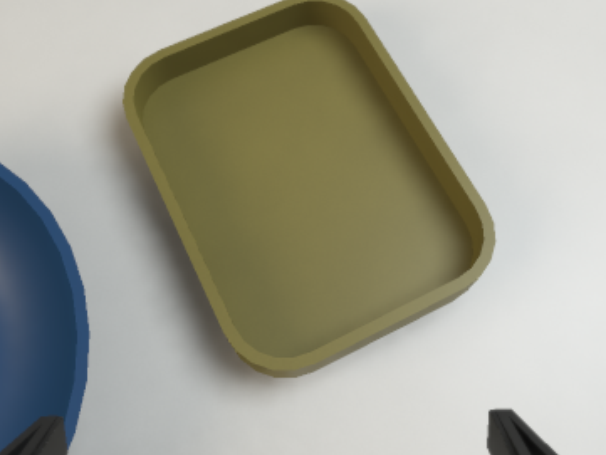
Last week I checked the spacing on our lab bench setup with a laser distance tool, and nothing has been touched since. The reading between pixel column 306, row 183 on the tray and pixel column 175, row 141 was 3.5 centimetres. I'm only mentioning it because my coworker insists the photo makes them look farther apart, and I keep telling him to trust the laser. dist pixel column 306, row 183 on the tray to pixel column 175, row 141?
3.5 centimetres

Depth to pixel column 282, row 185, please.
around 16.3 centimetres

